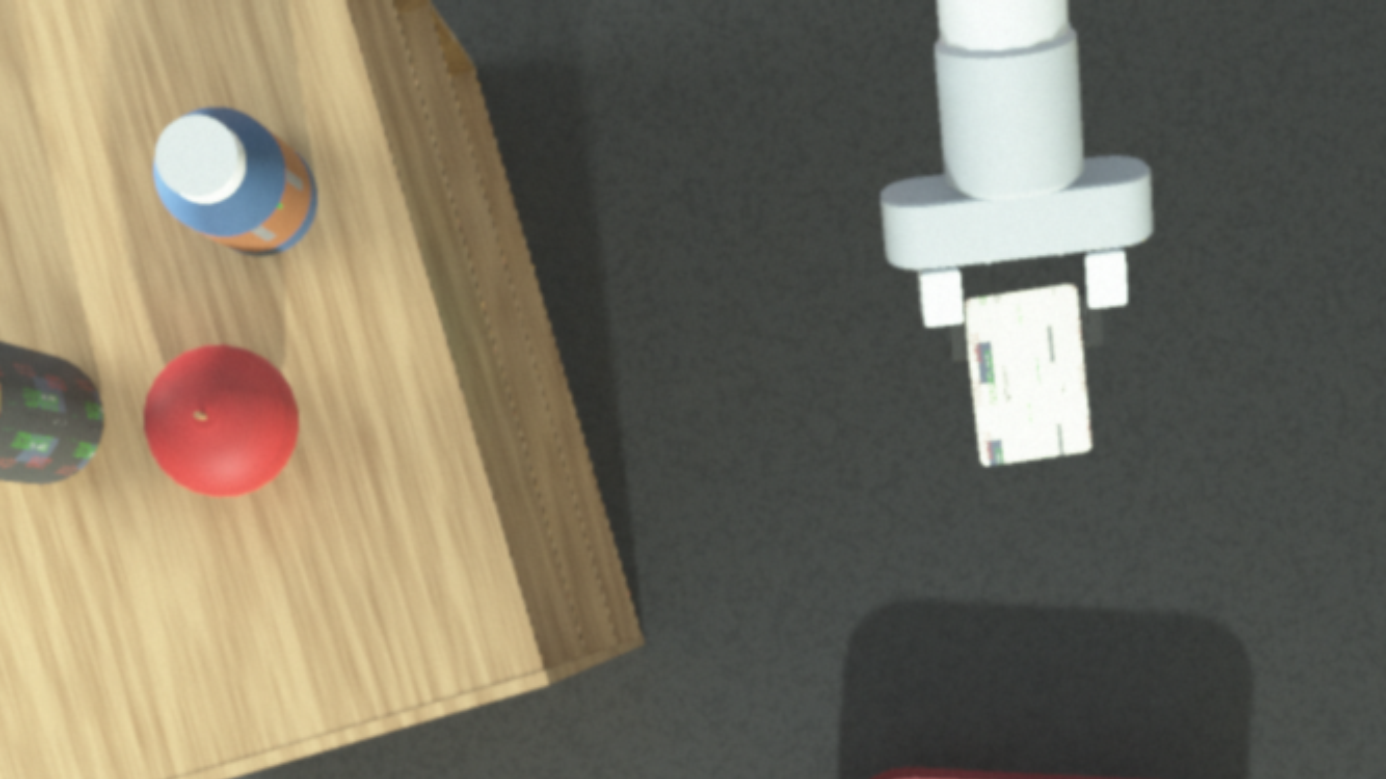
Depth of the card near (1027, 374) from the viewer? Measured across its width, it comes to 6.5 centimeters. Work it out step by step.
Actual span ≈ 6.5 cm, as given
Edge pixels: (974, 380), (1081, 369)
Span in pixels = √((1081 - 974)² + (380 - 369)²) = 108 px
Focal length ≈ 2450 px
Depth = focal length × actual span / span in pixels = 2450 × 6.5 / 108 = 147.5 cm
